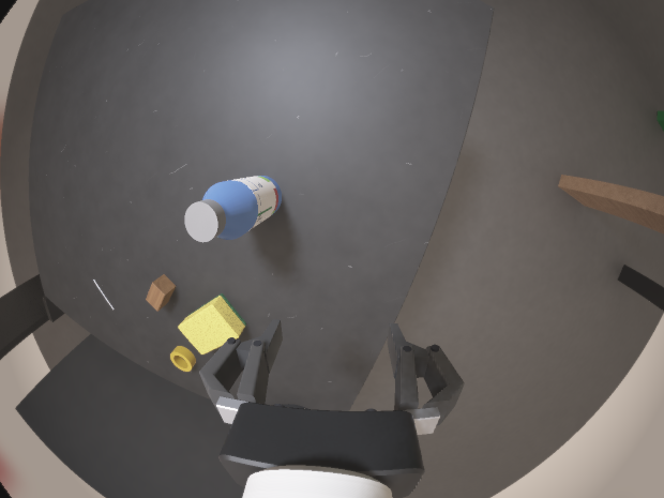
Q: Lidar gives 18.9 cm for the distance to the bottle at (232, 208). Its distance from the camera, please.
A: The answer is 18.9 cm.
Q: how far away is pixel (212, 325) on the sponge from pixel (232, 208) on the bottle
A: 21.4 cm
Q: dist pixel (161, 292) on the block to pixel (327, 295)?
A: It comes to 24.9 cm.
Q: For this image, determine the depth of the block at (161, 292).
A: That's 32.1 cm.
